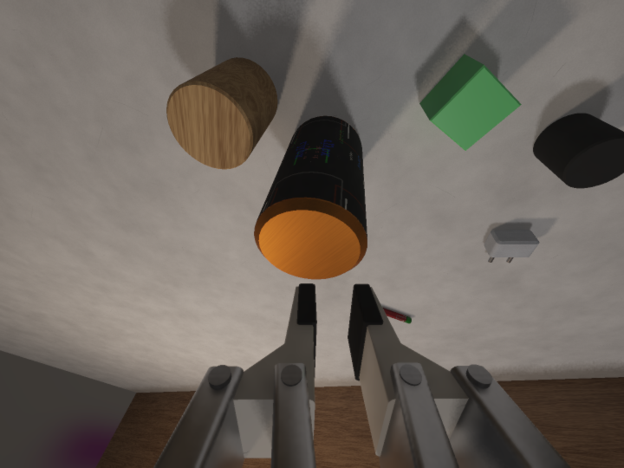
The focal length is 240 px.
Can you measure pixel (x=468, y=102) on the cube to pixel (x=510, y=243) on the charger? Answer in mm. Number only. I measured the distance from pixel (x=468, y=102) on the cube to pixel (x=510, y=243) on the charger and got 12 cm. 120
